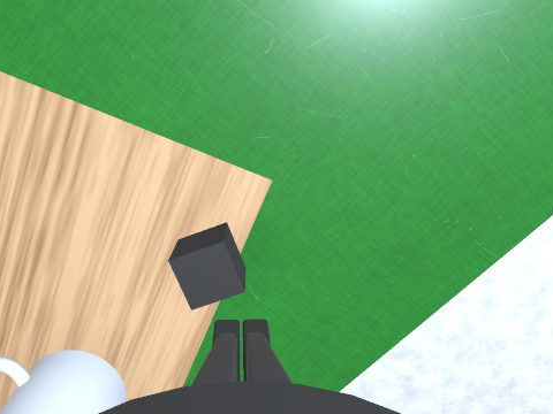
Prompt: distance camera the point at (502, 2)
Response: Maybe 26.9 cm.

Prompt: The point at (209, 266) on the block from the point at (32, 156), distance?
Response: Straight line: 14.1 cm.

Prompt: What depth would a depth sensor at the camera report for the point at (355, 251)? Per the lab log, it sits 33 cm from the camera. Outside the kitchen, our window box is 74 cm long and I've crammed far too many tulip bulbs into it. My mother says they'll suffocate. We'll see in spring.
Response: 33 cm from the camera.

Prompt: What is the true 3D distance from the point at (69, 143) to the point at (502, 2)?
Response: 30.3 cm

